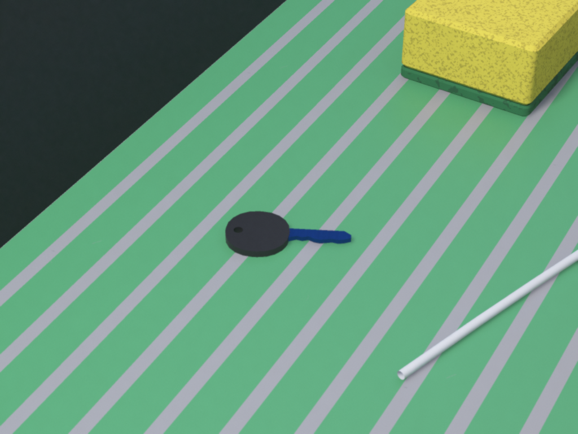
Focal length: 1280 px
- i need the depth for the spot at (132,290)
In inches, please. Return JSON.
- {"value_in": 20.4}
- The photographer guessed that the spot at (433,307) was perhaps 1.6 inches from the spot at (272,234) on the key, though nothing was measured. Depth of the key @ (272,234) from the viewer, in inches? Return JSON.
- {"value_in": 21.3}
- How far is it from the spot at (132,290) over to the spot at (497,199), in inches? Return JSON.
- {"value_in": 6.6}
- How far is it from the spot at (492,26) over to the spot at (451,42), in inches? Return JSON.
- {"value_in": 0.8}
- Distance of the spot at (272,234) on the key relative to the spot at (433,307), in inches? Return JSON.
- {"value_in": 3}
